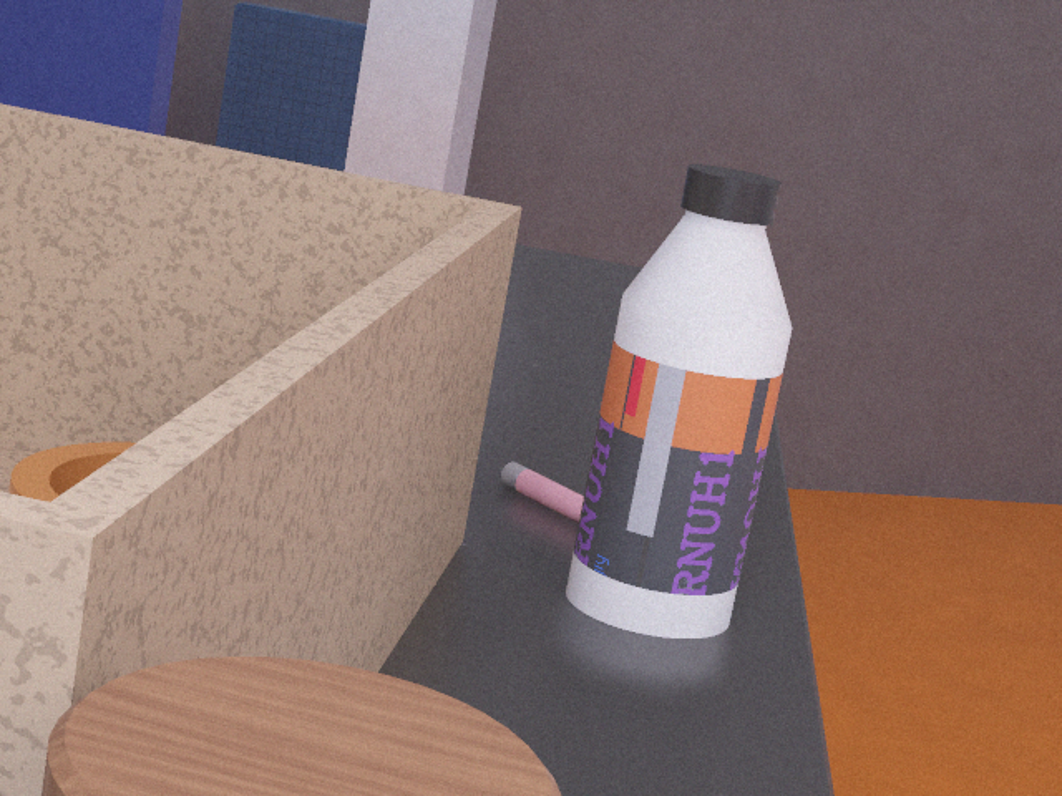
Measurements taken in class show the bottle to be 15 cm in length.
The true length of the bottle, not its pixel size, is 15 cm.
